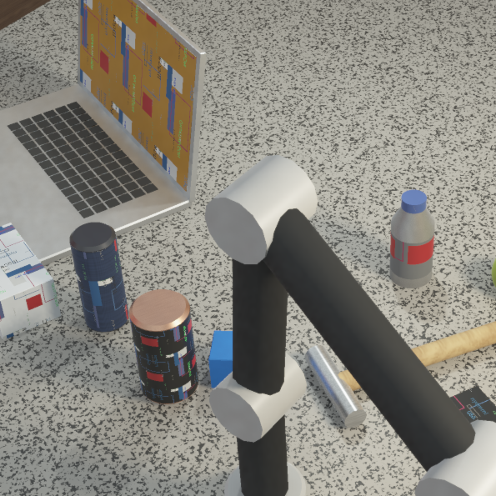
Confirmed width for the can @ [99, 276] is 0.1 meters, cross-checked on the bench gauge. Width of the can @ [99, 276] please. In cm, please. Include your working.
True size = 10.0 cm (from the question)
Answer: 10.0 cm
